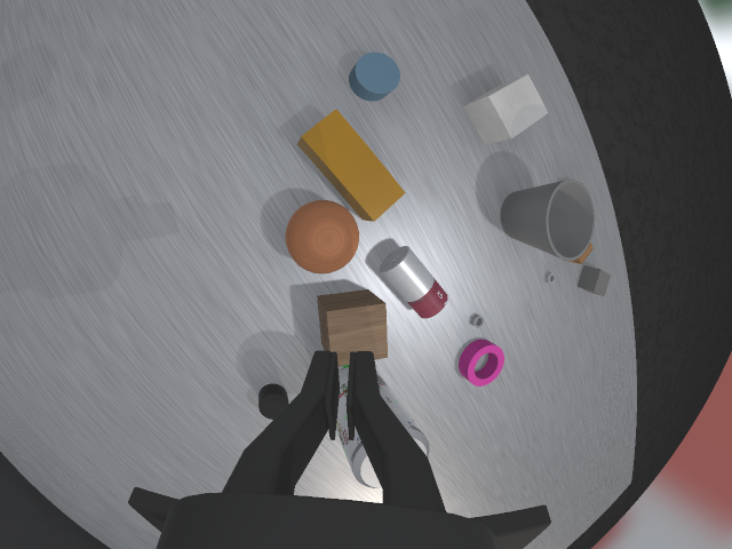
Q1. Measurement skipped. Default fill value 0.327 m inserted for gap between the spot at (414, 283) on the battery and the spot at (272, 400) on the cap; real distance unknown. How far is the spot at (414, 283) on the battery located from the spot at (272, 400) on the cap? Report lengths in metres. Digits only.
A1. 0.163

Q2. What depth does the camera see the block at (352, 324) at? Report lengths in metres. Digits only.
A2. 0.26

